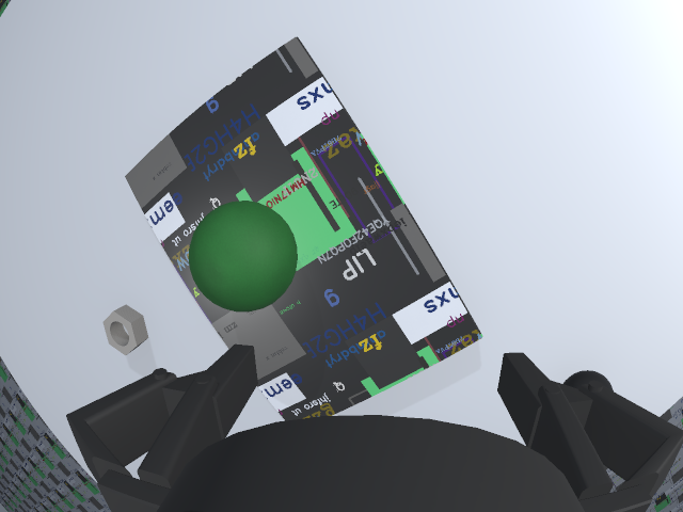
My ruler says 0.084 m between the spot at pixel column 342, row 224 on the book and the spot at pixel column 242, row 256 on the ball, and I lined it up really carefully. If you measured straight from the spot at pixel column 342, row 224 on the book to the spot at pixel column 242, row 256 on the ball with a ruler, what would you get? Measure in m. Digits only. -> 0.084
